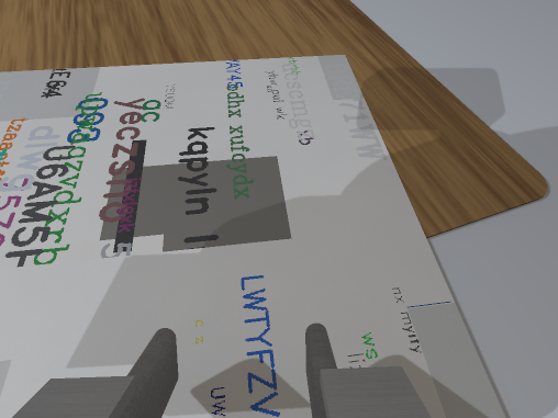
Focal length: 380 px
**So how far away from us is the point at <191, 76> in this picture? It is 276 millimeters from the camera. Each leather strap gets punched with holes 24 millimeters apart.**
276 millimeters

